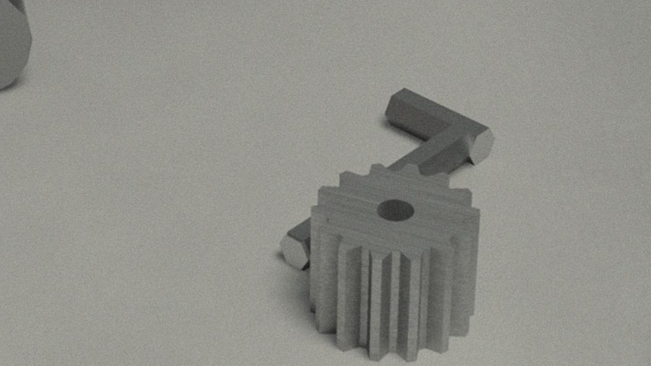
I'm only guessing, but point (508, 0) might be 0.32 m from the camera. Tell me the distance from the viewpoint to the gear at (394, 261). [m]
0.4 m.

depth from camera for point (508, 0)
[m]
0.51 m.

